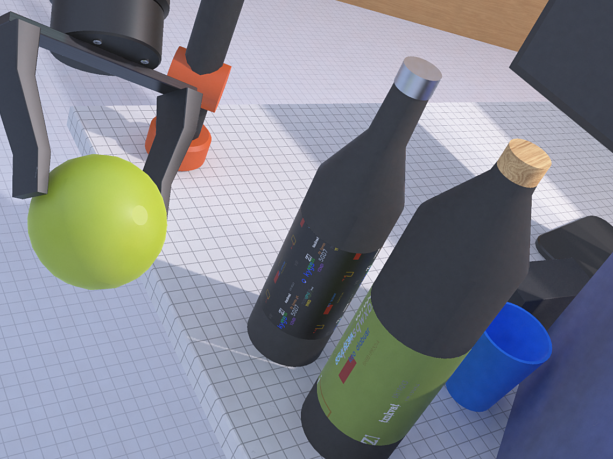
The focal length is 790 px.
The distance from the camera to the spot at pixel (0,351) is 136.3 cm.
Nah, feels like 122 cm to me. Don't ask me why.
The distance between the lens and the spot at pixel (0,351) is 136.3 cm.
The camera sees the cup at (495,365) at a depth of 70.8 cm.
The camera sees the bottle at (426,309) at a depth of 54.1 cm.
